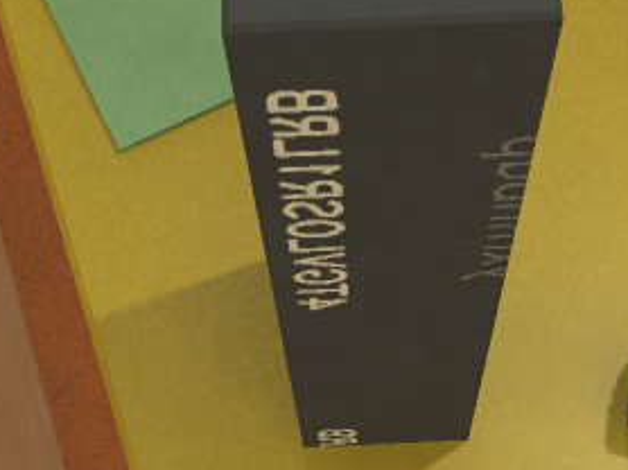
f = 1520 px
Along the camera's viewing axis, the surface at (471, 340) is 271 mm out.
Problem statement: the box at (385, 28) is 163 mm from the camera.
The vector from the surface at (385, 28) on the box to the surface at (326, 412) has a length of 162 mm.
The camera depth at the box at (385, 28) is 163 mm.
